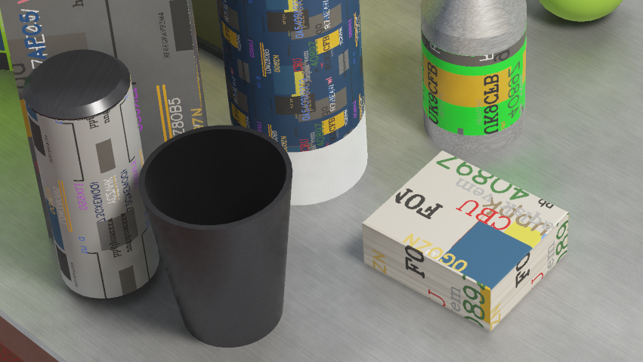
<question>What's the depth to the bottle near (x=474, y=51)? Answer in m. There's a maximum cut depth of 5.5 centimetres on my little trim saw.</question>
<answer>Roughly 0.981 meters</answer>
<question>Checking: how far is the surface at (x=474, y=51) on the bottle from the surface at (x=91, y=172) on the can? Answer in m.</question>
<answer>Roughly 0.224 meters</answer>
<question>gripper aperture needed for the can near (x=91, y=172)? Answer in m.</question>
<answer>Roughly 0.051 meters</answer>
